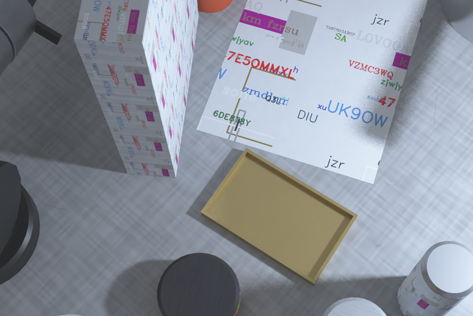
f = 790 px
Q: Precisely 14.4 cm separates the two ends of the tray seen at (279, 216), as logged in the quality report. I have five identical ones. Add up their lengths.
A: 72 cm
